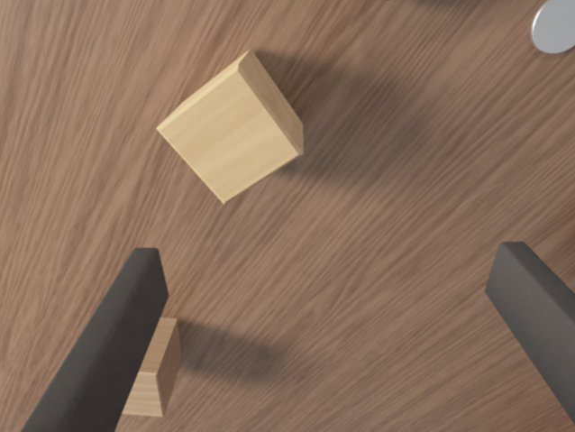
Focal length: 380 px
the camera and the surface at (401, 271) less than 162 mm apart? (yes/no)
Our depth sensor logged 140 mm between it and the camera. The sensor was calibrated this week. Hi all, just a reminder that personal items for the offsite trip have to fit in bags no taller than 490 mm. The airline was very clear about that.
yes
